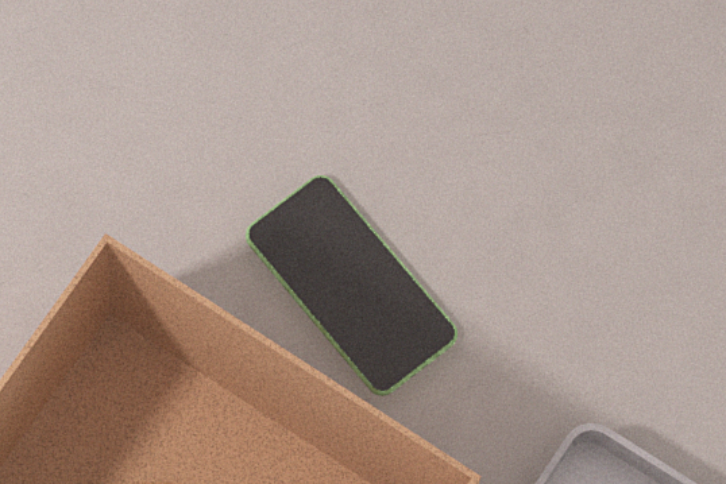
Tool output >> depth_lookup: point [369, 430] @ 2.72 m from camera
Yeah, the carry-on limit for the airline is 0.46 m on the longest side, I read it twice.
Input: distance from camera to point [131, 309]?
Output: 2.82 m
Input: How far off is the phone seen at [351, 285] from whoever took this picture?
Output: 2.88 m
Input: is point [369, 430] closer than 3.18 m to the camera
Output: yes
